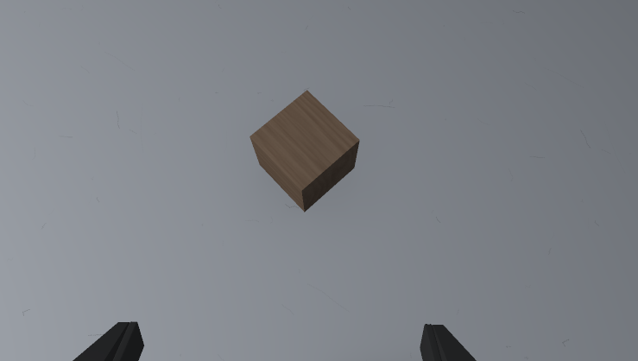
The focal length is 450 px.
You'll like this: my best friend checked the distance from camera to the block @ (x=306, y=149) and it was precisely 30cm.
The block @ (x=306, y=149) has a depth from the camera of 30cm.
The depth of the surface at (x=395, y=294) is 32cm.
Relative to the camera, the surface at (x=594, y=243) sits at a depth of 33.2cm.
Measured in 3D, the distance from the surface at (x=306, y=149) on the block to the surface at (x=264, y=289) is 10.6cm.
